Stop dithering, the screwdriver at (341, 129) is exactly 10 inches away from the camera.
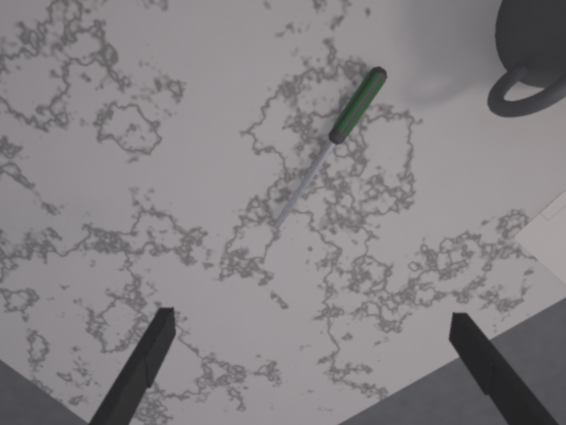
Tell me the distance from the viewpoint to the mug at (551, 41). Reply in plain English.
Seen from the camera, the mug at (551, 41) lies at a depth of 7.9 inches.
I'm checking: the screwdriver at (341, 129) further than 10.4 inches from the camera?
no
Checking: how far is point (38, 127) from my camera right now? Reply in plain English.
Relative to the camera, point (38, 127) sits at a depth of 10.2 inches.
